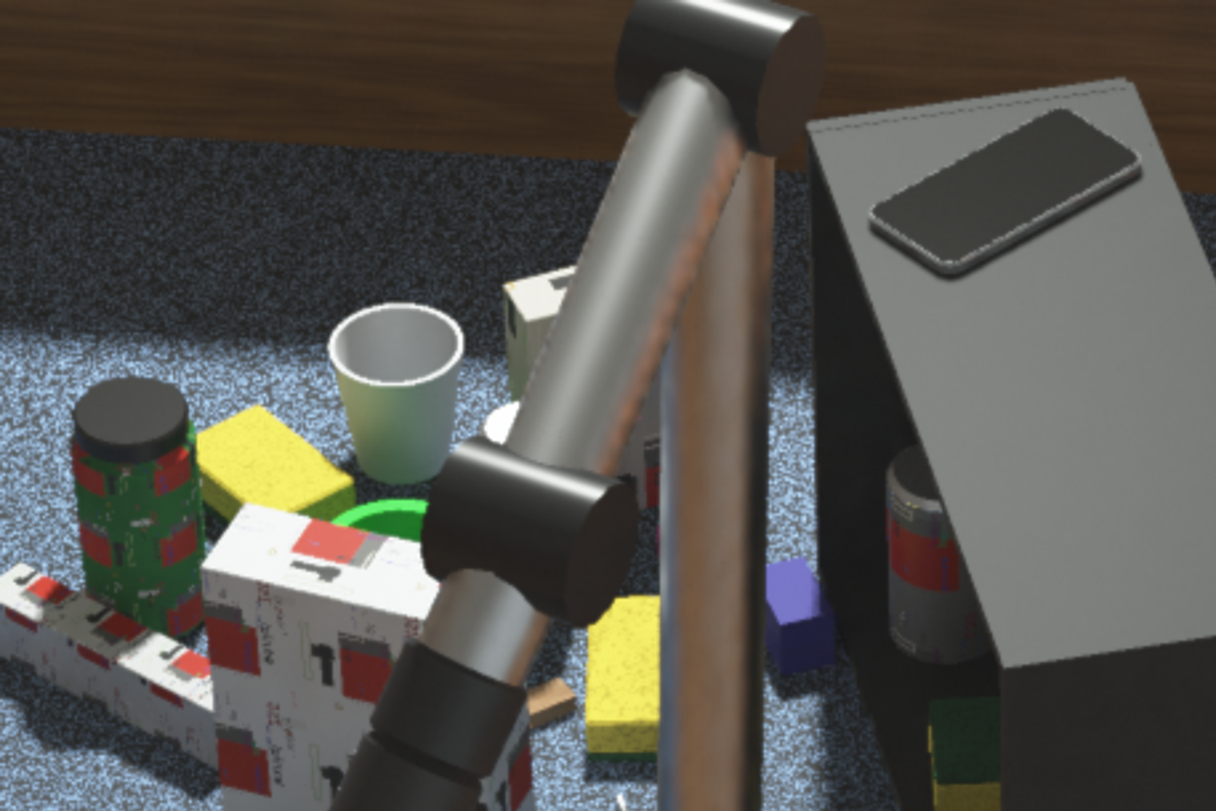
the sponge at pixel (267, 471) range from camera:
4.67 meters
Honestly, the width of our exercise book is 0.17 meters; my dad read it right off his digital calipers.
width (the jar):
0.07 meters
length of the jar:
0.15 meters
